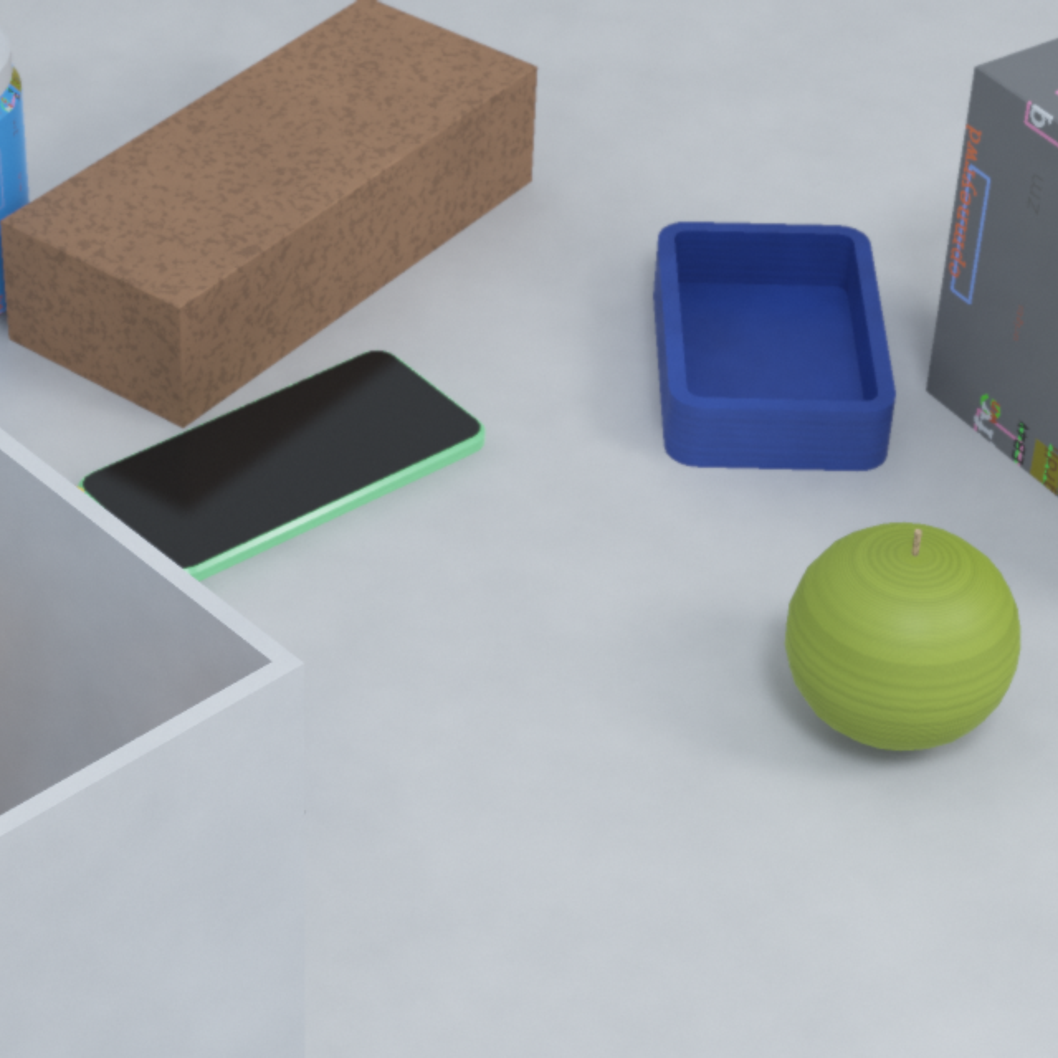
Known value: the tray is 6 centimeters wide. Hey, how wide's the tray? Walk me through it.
Real size = 6.0 cm (your figure)
Answer: 6.0 cm
